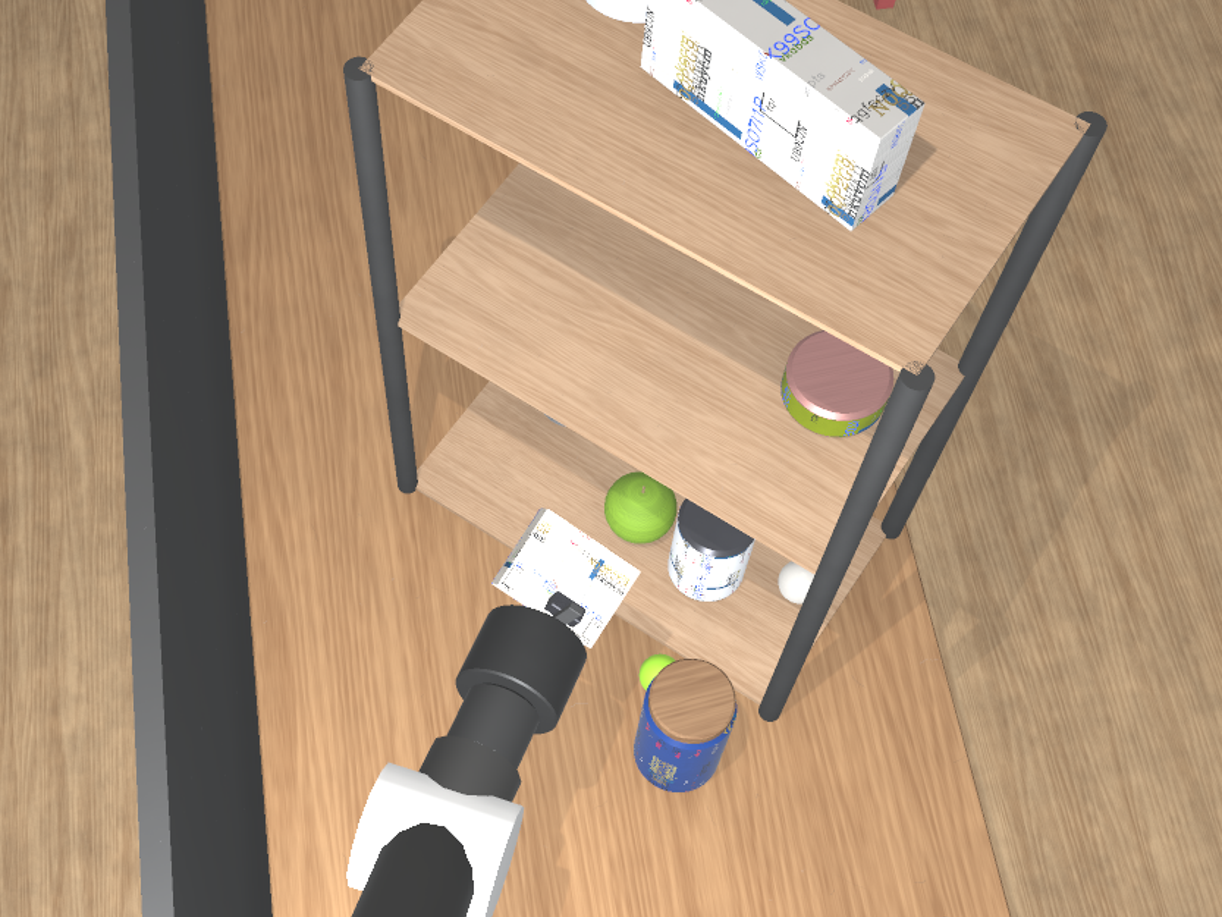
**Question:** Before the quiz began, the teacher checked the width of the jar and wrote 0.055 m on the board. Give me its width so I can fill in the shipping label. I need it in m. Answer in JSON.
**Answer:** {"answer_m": 0.055}

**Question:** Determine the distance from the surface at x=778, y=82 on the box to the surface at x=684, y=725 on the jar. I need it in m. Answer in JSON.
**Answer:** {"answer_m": 0.422}

